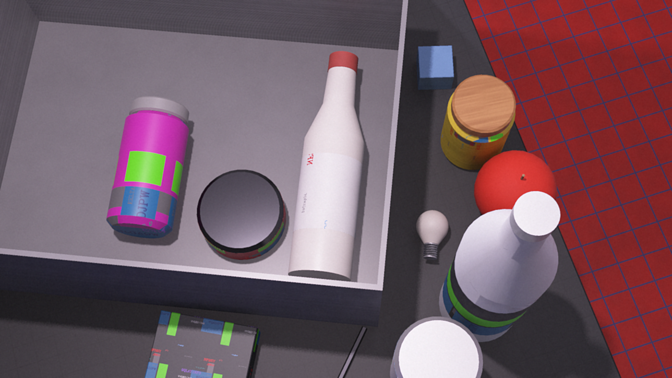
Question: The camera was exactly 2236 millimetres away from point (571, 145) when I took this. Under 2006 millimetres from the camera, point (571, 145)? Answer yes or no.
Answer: No.

